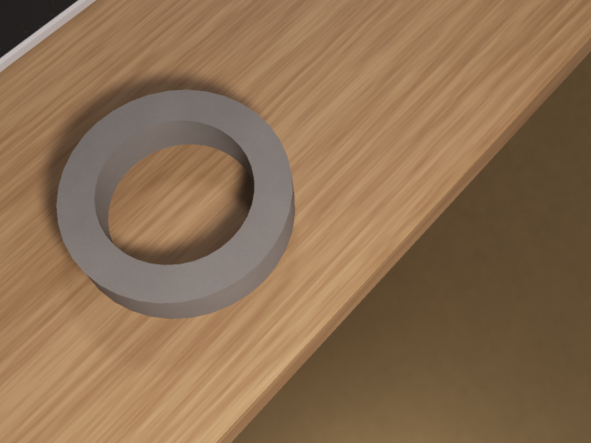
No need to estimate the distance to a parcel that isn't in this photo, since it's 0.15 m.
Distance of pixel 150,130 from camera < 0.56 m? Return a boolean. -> True
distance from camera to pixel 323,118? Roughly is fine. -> 0.41 m.
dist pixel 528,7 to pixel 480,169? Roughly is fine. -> About 0.1 m, straight-line.
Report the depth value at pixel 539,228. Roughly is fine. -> About 1.33 m.
